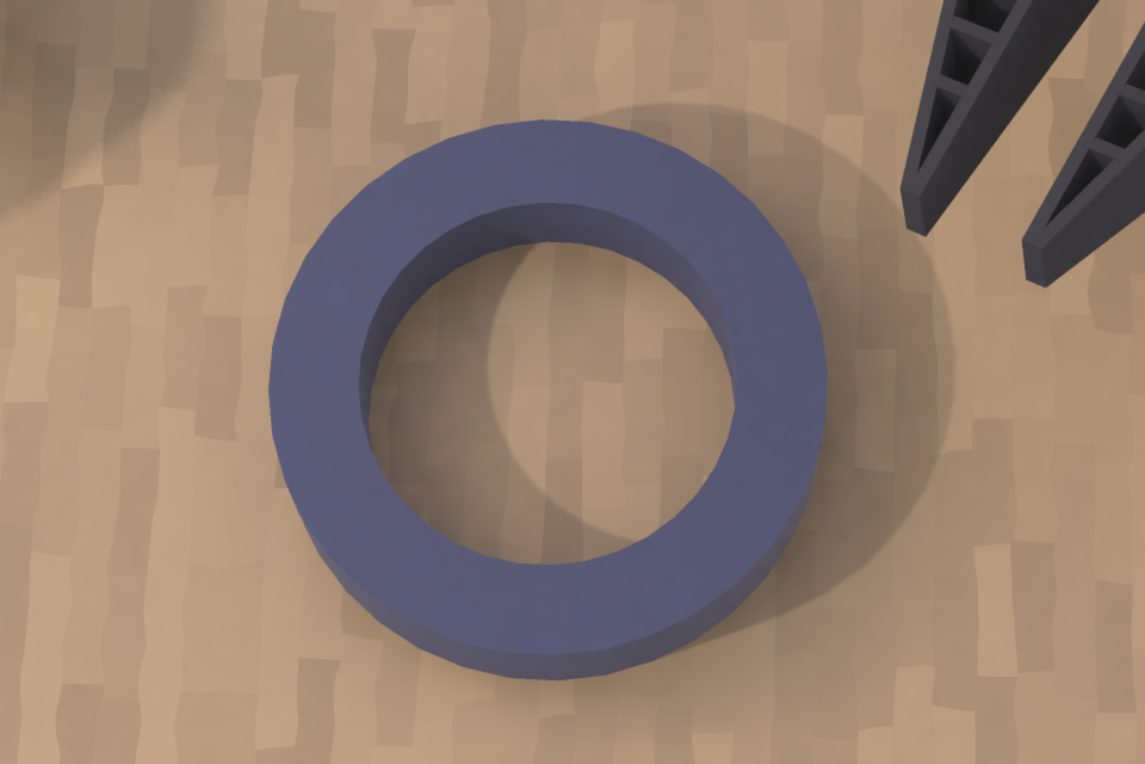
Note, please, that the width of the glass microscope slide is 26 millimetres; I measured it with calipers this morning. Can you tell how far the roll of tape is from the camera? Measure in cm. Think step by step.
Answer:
Real span ~ 11.2 cm
Edges: (268, 386), (825, 413)
Span in pixels = sqrt((825 - 268)**2 + (413 - 386)**2) = 558 px
Focal length ~ 3330 px
Distance = focal length * real span / span in pixels = 3330 * 11.2 / 558 = 66.8 cm
